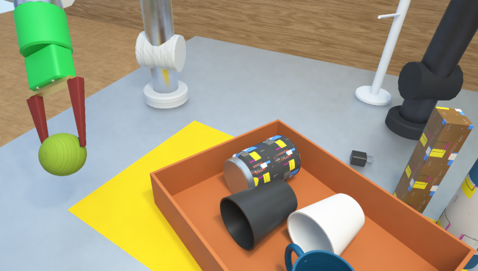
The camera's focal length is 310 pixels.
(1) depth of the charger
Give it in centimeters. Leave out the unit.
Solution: 66.9
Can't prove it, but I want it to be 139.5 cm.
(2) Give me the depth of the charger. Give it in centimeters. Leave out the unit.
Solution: 66.9
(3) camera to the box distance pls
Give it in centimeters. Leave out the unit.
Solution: 47.6
